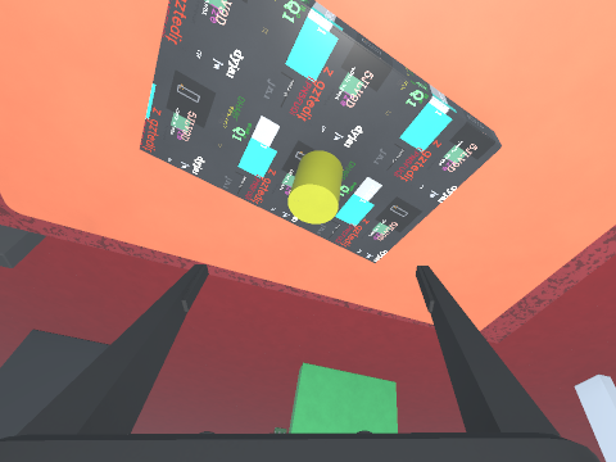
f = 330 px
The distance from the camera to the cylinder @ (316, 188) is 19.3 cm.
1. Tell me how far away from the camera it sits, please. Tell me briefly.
The cylinder @ (316, 188) sits 19.3 cm from the camera.
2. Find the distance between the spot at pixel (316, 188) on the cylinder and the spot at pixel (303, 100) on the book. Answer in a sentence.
The direct distance between the spot at pixel (316, 188) on the cylinder and the spot at pixel (303, 100) on the book works out to 5.3 cm.
